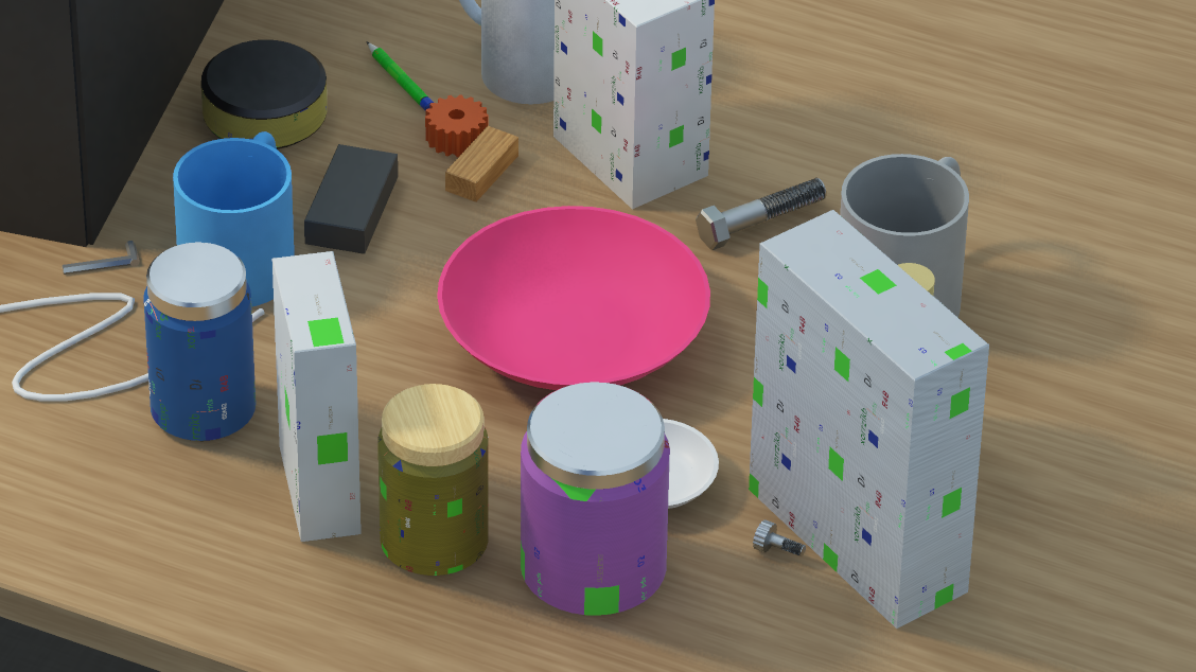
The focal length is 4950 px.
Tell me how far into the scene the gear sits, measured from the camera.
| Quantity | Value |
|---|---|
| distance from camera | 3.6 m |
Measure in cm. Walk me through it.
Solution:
Depth = 360.0 cm, as given
So the depth is 360.0 cm.
